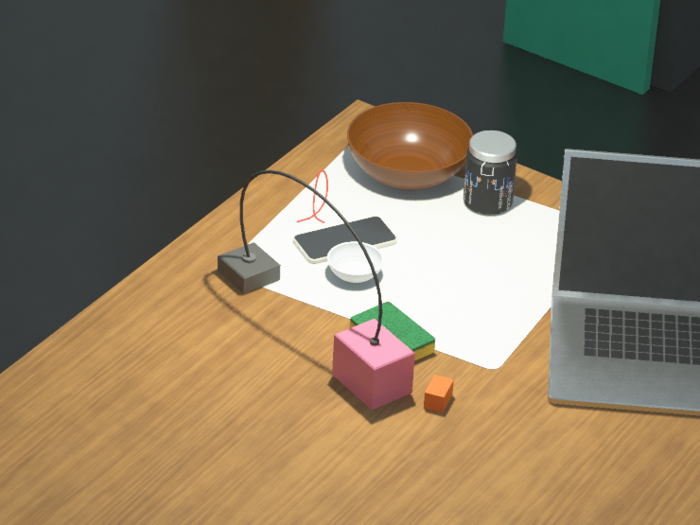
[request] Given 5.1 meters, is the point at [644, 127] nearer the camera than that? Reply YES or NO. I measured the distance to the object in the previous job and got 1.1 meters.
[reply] NO
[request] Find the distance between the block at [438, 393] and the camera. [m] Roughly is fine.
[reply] 4 meters or so.
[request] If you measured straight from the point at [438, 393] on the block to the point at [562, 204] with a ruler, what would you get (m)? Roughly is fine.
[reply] About 0.4 meters apart.
